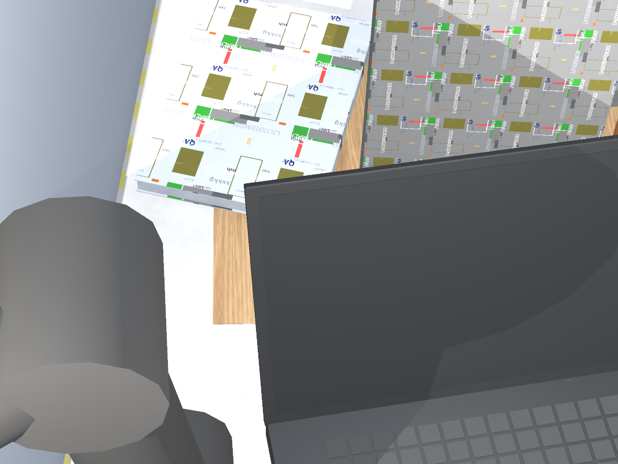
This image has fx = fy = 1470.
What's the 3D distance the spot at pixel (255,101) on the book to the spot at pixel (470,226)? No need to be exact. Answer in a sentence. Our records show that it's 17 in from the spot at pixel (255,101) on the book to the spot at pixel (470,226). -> You said it's 17 in.
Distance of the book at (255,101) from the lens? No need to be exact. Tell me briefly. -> 71 in from the camera.
